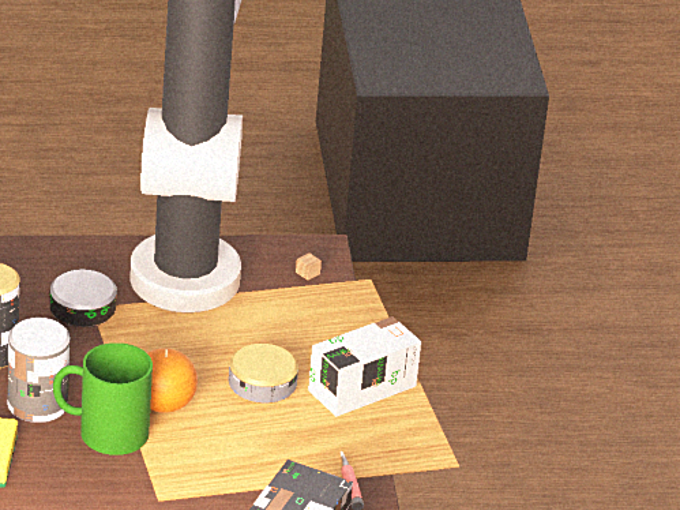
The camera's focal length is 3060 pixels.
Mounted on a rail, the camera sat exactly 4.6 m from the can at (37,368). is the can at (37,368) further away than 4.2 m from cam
Yes.
